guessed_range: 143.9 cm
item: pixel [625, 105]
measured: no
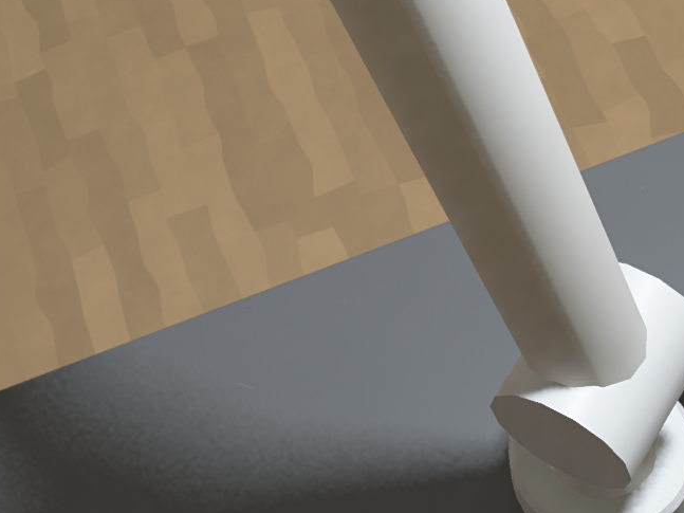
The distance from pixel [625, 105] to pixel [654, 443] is 129.6 cm.
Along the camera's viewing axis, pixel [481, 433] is 101.7 cm out.
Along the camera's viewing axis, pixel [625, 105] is 216.8 cm out.
